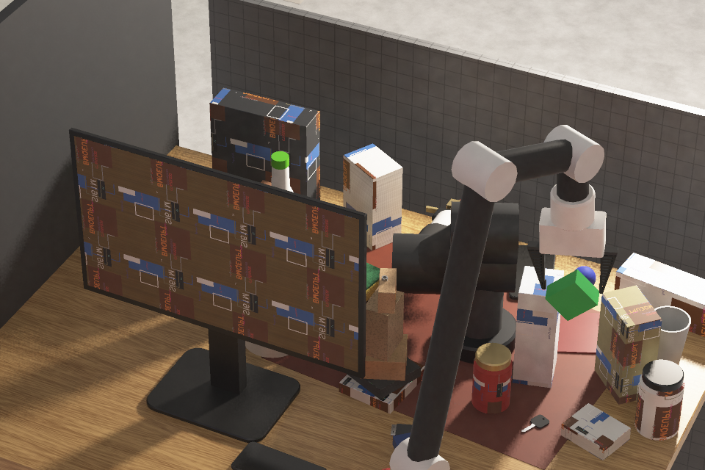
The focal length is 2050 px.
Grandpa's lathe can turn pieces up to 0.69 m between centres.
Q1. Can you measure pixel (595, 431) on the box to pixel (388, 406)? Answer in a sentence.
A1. In the real scene, pixel (595, 431) on the box and pixel (388, 406) are separated by 0.34 m, point to point.

